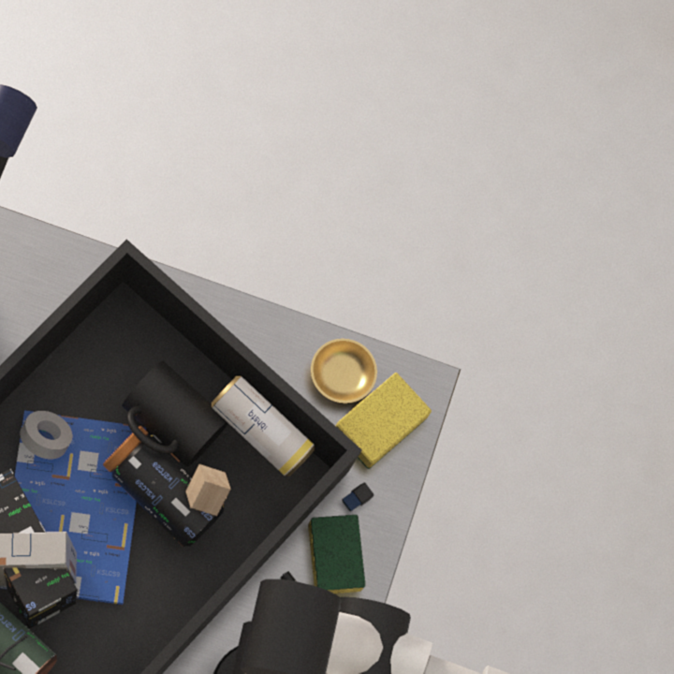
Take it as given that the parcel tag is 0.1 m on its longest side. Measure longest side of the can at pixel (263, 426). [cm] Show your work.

Depth ≈ 279.3 cm
Endpoints: (223, 389), (302, 463)
Size in the image = sqrt((302 - 223)^2 + (463 - 389)^2) = 108 px
Focal length ≈ 2250 px
Actual size = depth * size in the image / focal length = 279.3 * 108 / 2250 = 13.4 cm
